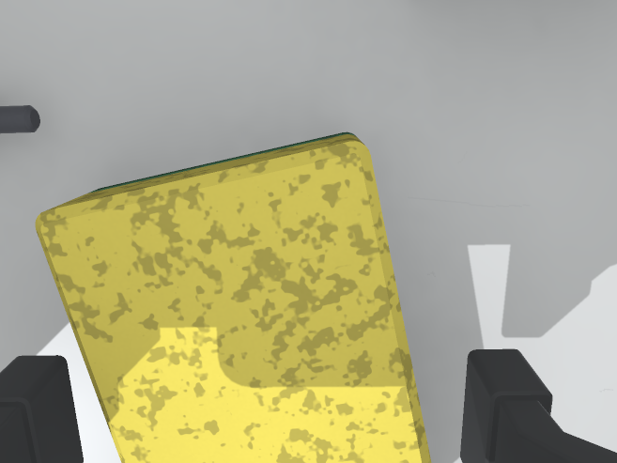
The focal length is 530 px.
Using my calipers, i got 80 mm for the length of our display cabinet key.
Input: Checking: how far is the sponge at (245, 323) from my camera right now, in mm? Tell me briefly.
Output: Roughly 97 mm from the viewpoint.
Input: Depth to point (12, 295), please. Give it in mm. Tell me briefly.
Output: That's 126 mm.
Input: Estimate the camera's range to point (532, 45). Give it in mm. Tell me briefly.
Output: 110 mm from the camera.
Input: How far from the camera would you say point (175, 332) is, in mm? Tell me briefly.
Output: 98 mm.
